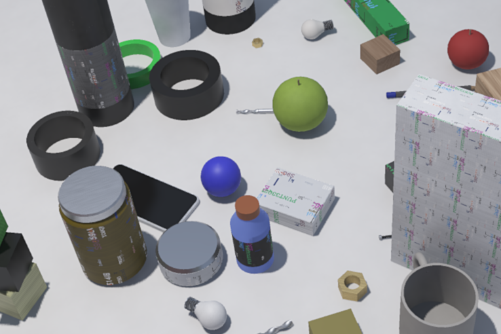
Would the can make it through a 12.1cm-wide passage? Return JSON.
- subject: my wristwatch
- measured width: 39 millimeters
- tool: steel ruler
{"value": true}
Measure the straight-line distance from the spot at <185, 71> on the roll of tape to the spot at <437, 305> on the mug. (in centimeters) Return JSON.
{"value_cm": 56}
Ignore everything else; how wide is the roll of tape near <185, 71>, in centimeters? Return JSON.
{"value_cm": 10.7}
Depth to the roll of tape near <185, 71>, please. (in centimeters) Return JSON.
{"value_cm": 137.2}
